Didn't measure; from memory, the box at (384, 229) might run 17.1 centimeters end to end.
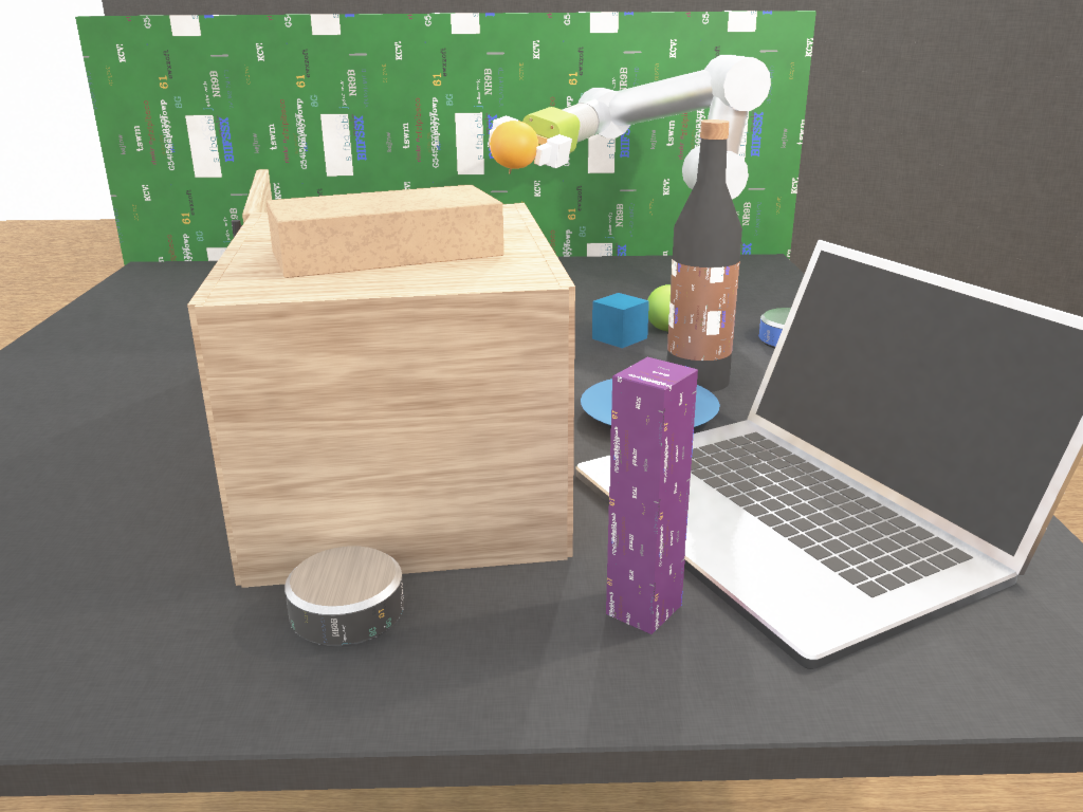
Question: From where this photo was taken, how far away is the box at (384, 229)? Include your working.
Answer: True size ≈ 17.9 cm
Edge pixels: (271, 239), (502, 221)
Size in pixels = √((502 − 271)² + (239 − 221)²) = 232 px
Focal length ≈ 910 px
Distance = focal length × true size ÷ size in pixels = 910 × 17.9 ÷ 232 = 70.2 cm
